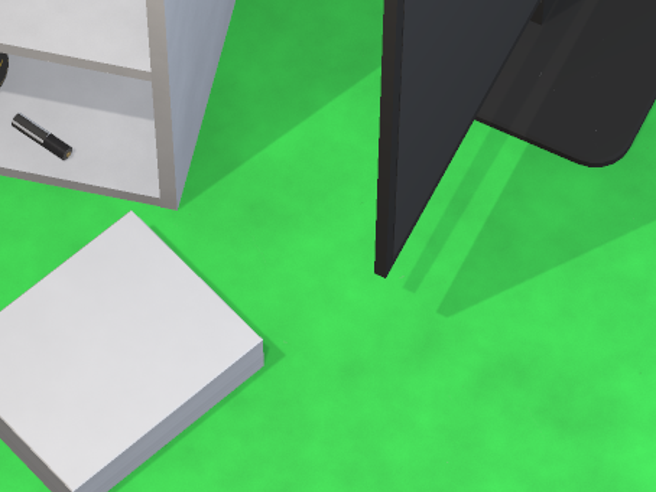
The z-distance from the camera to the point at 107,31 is 2.2m.
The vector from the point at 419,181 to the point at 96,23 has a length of 0.2m.
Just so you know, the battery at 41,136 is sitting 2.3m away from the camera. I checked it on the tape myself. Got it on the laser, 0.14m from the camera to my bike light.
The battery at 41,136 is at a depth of 2.3m.
